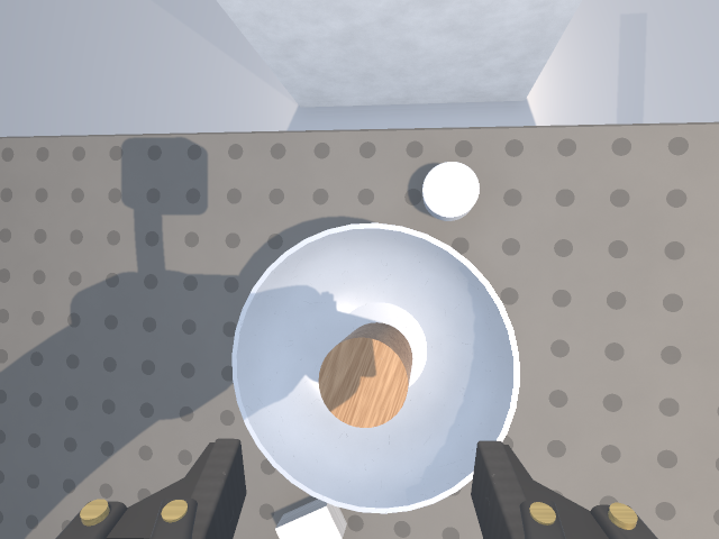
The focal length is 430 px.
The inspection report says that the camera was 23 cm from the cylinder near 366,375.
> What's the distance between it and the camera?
23 cm.
